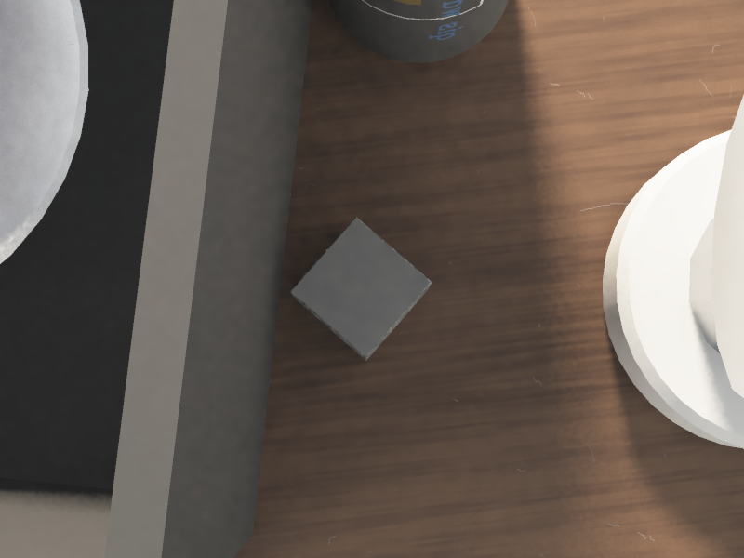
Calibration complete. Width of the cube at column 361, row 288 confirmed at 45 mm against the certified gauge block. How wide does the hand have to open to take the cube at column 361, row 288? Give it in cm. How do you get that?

Actual span: about 4.5 cm (as stated)
No estimate is needed, so the answer is 4.5 cm.
